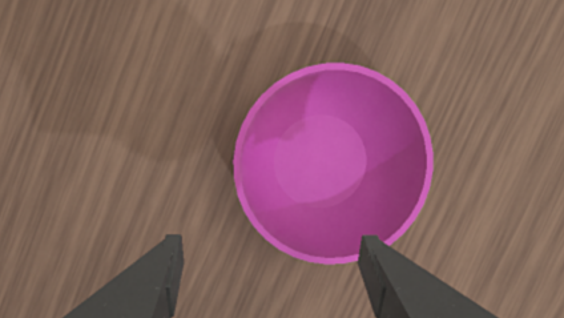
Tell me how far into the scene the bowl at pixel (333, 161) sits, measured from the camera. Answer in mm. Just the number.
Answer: 242
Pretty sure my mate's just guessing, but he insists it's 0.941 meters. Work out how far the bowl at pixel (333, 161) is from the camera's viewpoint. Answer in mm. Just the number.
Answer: 242
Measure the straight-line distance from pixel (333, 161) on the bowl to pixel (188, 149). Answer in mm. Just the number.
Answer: 80
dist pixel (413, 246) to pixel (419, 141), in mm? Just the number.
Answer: 69
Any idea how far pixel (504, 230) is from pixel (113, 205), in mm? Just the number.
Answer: 223
